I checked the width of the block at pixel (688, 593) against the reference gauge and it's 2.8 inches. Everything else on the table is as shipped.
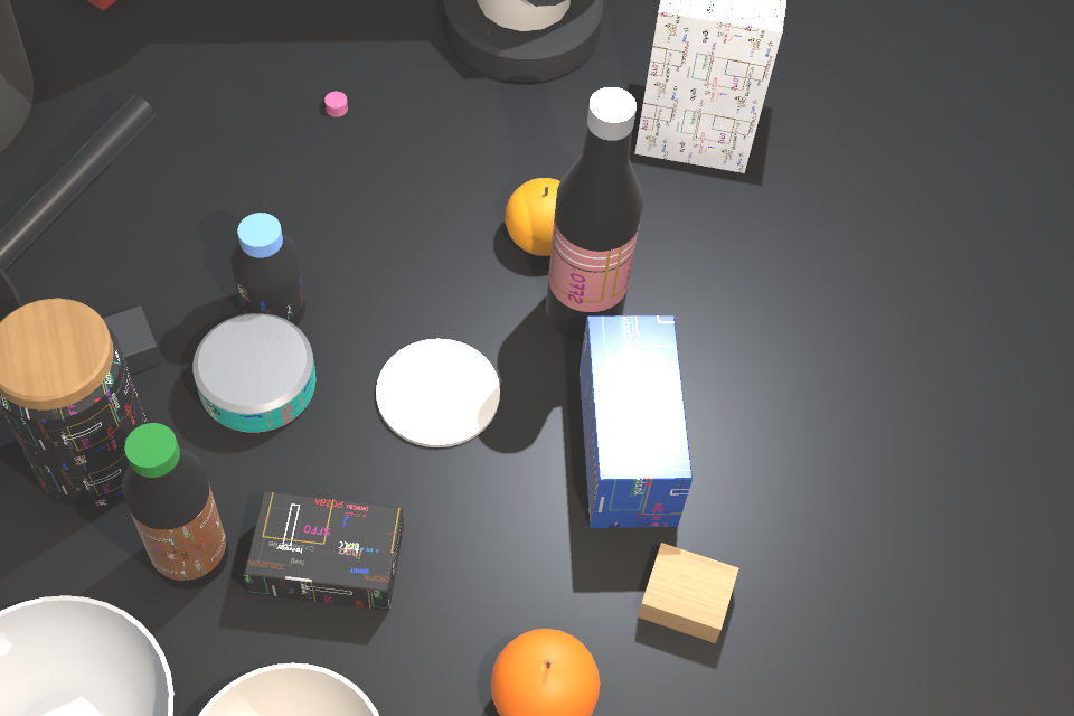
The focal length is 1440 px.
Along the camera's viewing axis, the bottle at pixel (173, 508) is 44.8 inches out.
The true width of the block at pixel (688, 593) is 2.8 inches.
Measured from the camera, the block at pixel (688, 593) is 49.1 inches away.
